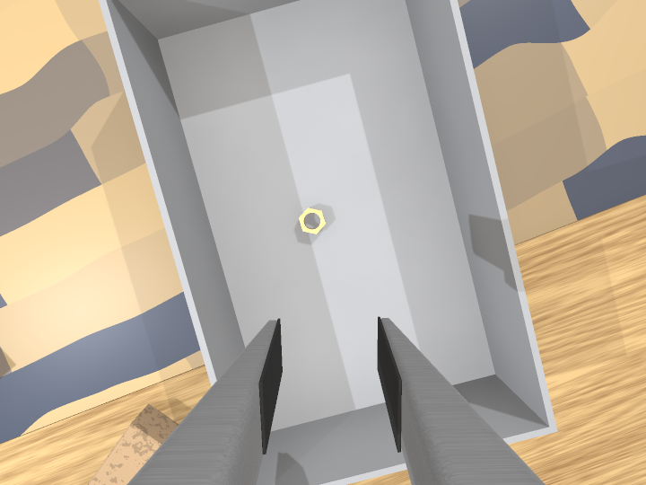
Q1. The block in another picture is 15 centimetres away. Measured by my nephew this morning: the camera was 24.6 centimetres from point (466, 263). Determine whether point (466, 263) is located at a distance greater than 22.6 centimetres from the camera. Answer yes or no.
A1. yes

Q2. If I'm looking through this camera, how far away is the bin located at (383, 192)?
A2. ~24.3 centimetres

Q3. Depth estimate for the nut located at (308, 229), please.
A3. ~23.8 centimetres

